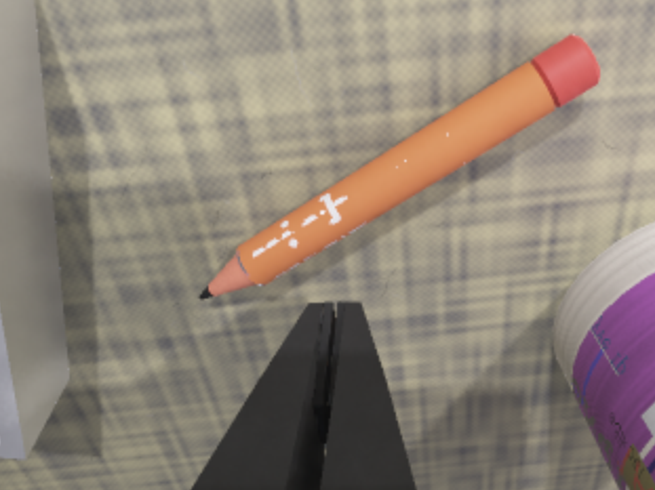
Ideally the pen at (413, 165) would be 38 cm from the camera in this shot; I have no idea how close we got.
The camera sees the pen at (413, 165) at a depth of 11 cm.
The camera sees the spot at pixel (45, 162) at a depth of 12 cm.
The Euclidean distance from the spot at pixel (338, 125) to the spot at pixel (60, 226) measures 7 cm.
